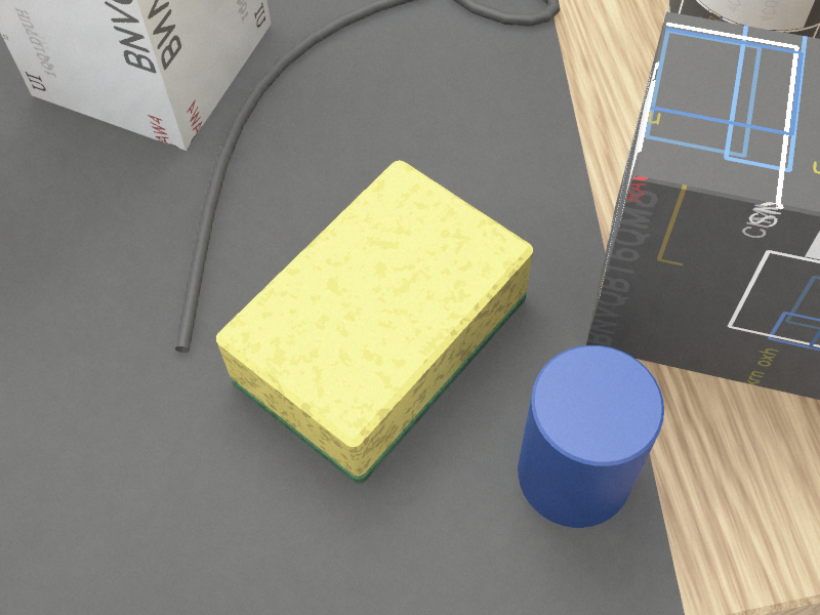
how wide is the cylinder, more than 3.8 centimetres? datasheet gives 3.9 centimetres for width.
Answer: Yes.
